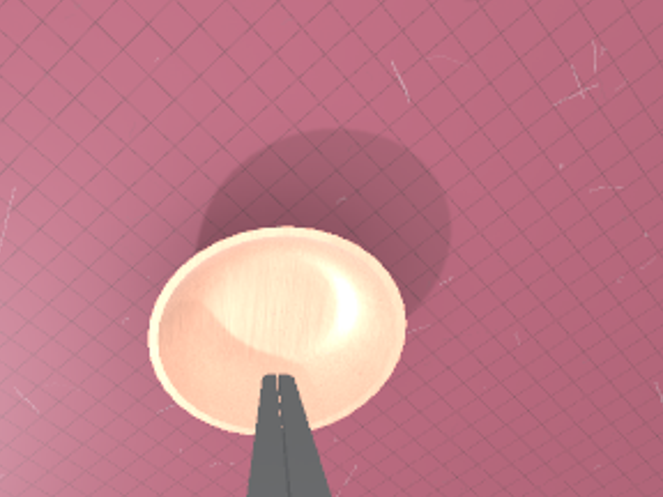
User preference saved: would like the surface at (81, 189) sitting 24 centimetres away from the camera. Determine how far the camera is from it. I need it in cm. 20.1
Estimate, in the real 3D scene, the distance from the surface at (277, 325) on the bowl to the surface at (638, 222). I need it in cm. 12.9
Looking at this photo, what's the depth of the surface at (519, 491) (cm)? 30.6
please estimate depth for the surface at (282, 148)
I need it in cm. 20.7
